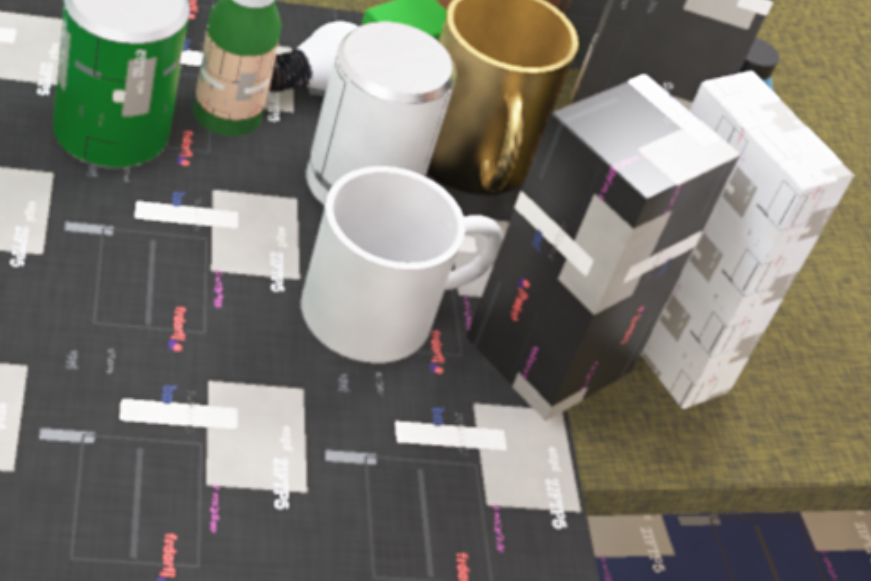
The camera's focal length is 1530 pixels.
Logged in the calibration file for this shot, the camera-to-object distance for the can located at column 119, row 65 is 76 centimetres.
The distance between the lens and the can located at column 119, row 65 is 76 centimetres.
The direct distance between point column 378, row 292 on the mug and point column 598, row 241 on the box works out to 11 centimetres.
